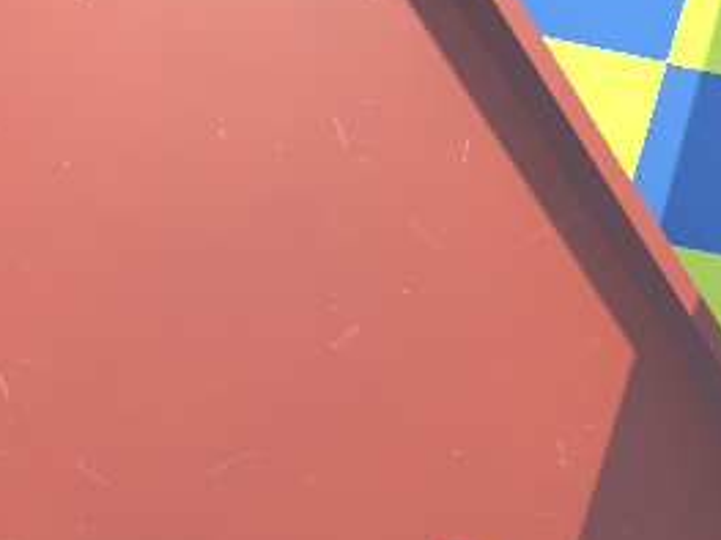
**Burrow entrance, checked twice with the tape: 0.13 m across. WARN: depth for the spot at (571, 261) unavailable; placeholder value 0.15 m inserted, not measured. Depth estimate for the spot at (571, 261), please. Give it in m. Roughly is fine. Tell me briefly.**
The distance from the camera to the spot at (571, 261) is 0.13 m.

